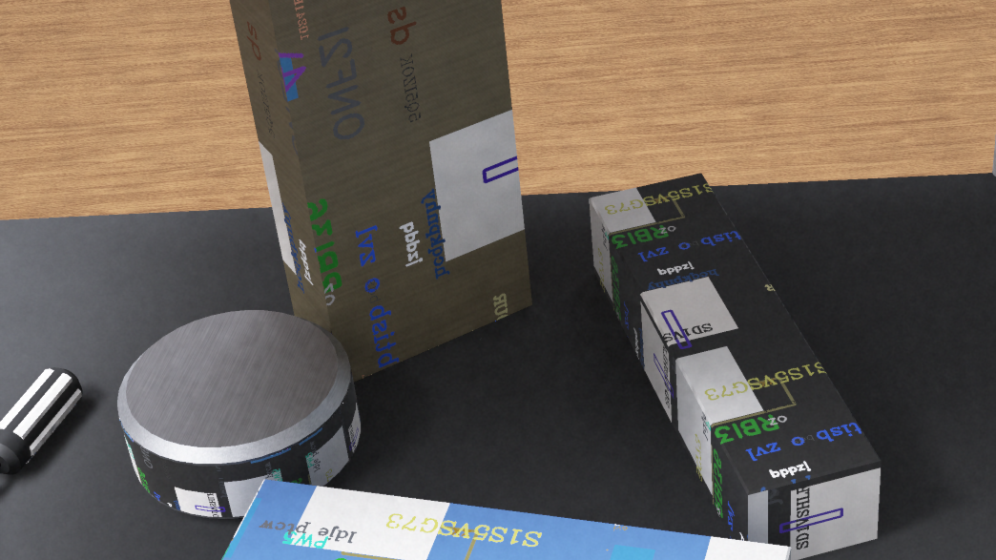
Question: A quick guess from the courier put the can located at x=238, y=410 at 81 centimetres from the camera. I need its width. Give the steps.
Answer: Distance ~ 69.4 cm
Edge pixels: (128, 445), (352, 379)
Span in pixels = sqrt((352 - 128)**2 + (445 - 379)**2) = 234 px
Focal length ~ 1940 px
Real span = distance * span in pixels / focal length = 69.4 * 234 / 1940 = 8.4 cm
